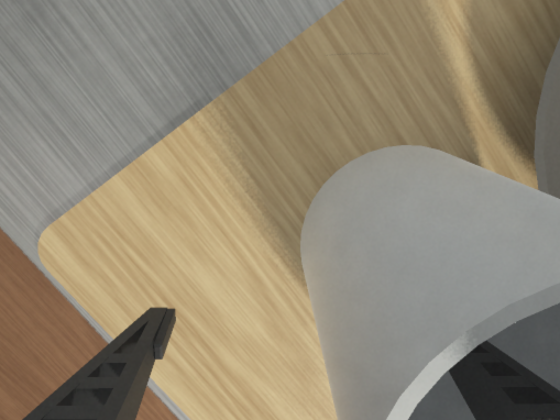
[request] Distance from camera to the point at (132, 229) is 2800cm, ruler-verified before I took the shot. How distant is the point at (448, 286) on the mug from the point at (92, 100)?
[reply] Approximately 13.3cm.
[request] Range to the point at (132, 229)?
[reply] About 16.3cm, going by the photo. Is 2800cm a typo?
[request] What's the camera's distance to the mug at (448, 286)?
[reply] Approximately 7.1cm.
